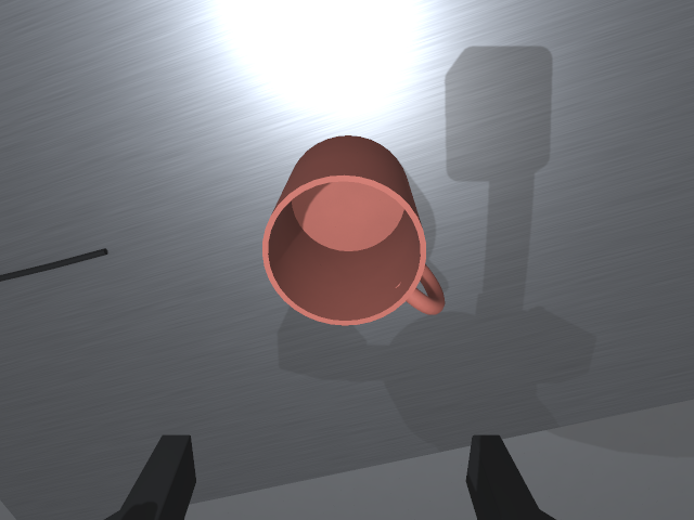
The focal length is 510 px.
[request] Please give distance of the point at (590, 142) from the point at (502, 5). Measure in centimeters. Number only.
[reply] 10
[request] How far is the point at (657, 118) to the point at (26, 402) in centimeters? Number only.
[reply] 53
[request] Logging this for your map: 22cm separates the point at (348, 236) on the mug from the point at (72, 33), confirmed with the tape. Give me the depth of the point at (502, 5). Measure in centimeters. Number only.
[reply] 31
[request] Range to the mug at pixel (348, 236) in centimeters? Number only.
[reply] 37
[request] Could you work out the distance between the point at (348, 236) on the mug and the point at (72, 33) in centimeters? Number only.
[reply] 22
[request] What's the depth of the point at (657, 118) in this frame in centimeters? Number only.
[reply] 33
